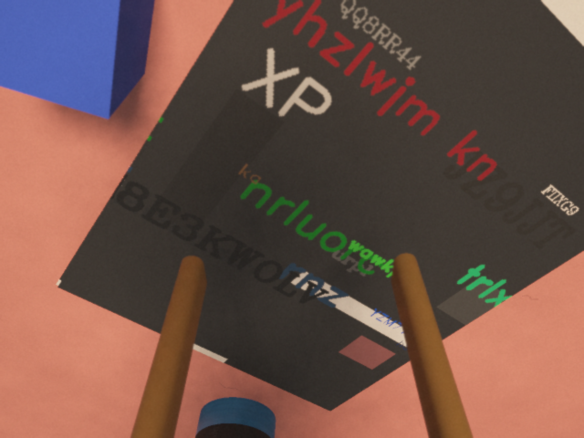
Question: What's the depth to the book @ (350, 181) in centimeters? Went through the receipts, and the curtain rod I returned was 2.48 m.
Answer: 15.3 centimetres.

